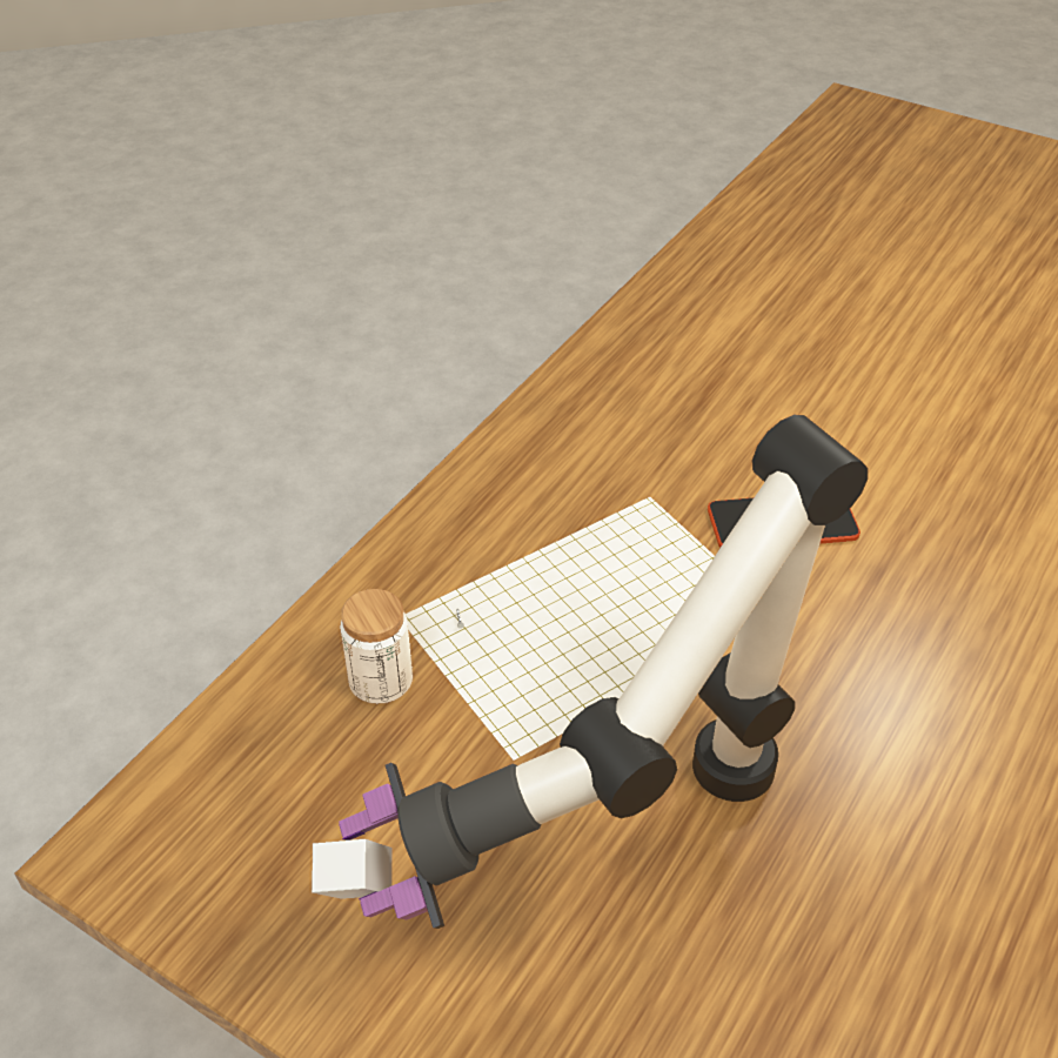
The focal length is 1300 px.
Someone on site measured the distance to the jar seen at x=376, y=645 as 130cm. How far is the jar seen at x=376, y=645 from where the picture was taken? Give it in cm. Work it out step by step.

Distance = 130.0 cm (from the question)
So the depth is 130.0 cm.
